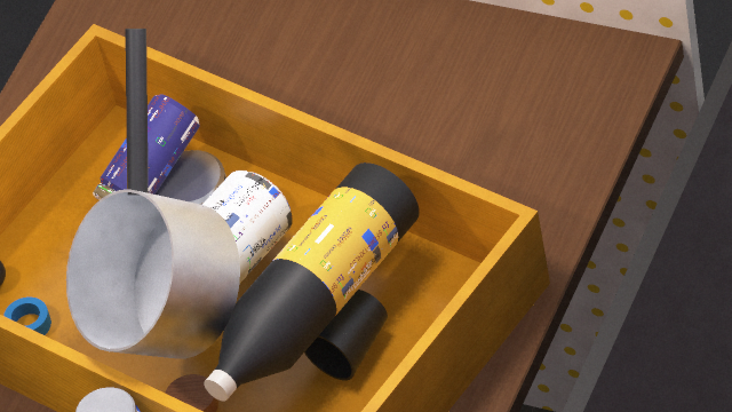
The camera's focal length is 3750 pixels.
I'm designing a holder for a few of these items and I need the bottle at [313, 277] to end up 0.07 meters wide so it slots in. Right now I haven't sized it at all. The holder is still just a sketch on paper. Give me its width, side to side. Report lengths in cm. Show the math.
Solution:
Distance ≈ 392.4 cm
Opposite edges: (273, 259), (336, 313)
Size in pixels = √((336 − 273)² + (313 − 259)²) = 83 px
True size = distance × size in pixels ÷ focal length = 392.4 × 83 ÷ 3750 = 8.7 cm
